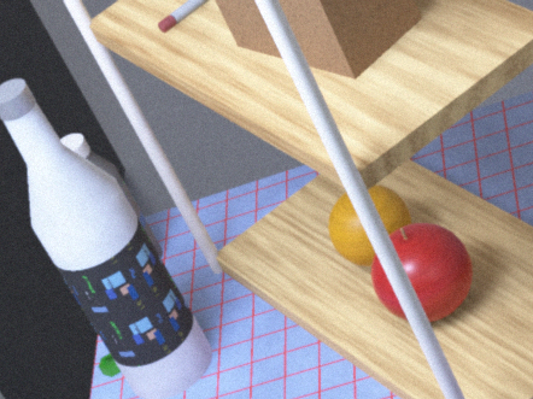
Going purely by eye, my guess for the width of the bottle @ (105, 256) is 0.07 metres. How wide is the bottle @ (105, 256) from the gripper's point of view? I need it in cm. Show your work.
Distance from the camera ≈ 152.2 cm
Endpoints: (54, 261), (134, 212)
Apparent size = √((134 − 54)² + (261 − 212)²) = 94 px
Focal length ≈ 1920 px
Real size = distance from the camera × apparent size / focal length = 152.2 × 94 / 1920 = 7.5 cm
